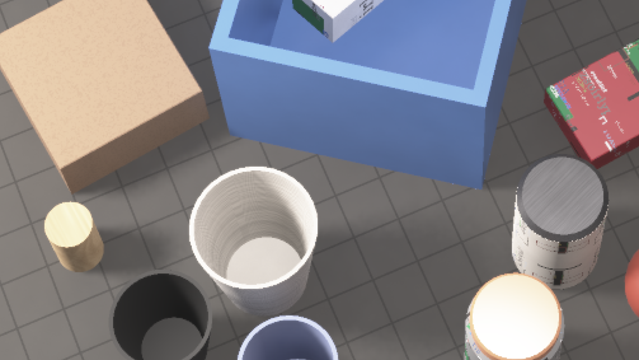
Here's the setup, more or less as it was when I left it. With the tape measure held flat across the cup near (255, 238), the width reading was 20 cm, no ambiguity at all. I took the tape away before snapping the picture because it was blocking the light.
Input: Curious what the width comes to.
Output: 20 cm.
